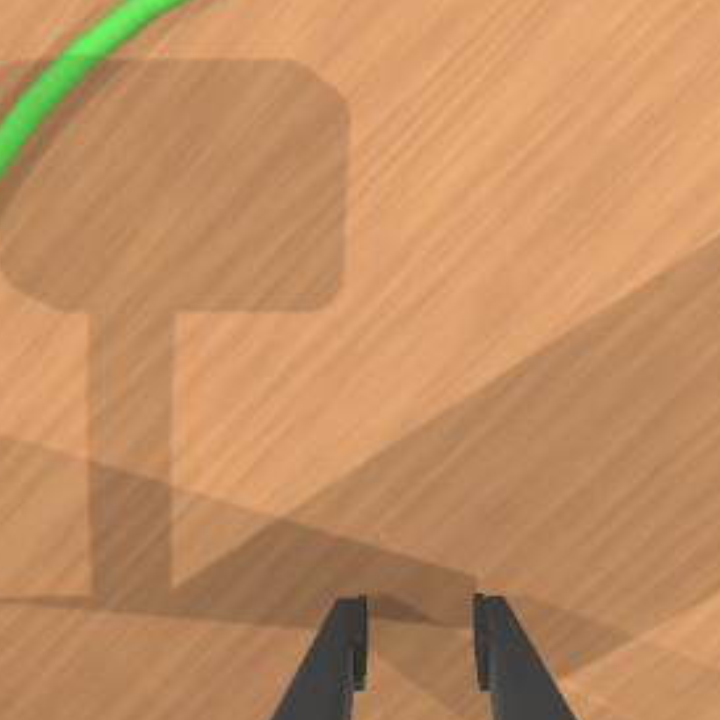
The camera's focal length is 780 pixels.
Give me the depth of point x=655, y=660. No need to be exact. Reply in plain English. The camera is 6in from point x=655, y=660.
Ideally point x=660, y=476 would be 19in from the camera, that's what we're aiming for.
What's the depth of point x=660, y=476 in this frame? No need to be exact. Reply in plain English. It's about 6in away.
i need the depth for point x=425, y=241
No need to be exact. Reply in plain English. It's roughly 6in from the lens.
